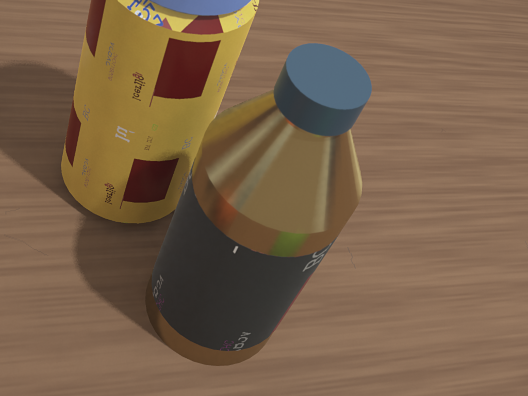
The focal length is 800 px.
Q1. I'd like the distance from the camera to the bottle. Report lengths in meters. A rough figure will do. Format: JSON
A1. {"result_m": 0.27}

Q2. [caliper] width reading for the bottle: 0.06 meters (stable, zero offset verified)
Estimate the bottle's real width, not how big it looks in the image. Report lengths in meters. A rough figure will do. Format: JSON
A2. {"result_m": 0.06}

